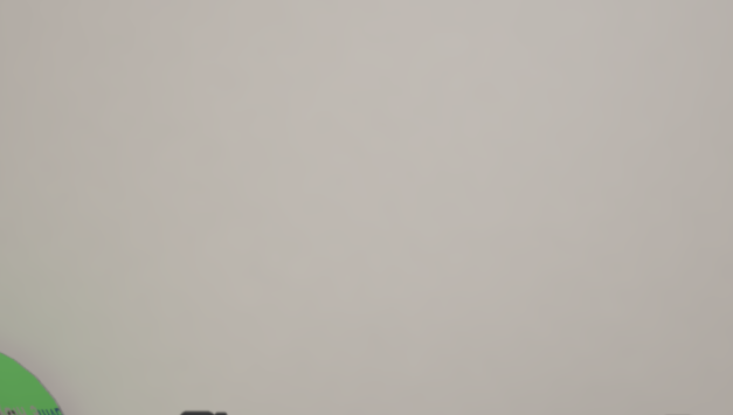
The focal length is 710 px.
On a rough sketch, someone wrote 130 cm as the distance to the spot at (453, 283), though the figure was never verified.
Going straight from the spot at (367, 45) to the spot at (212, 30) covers 4 cm.
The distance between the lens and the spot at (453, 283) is 15 cm.
